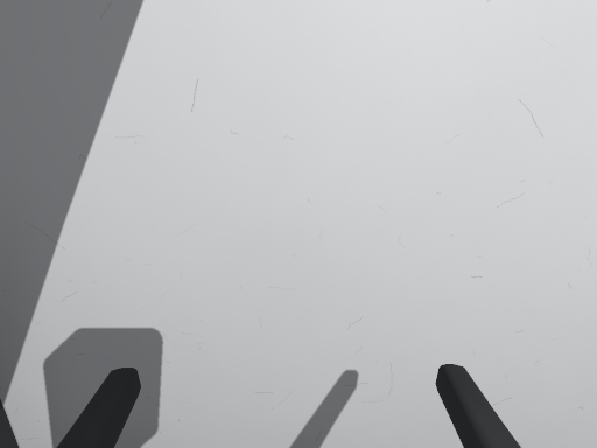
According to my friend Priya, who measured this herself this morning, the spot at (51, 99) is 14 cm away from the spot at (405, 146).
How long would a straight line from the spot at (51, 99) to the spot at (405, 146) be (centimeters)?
14 cm.
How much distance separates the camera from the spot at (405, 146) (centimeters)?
15 cm.
